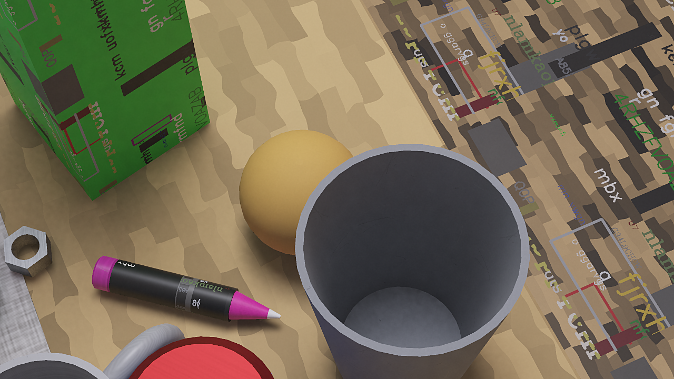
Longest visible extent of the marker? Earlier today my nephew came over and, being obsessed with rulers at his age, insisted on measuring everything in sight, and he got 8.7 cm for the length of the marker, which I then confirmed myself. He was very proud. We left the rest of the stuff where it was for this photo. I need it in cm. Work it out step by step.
Real span = 8.7 cm, as given
Answer: 8.7 cm
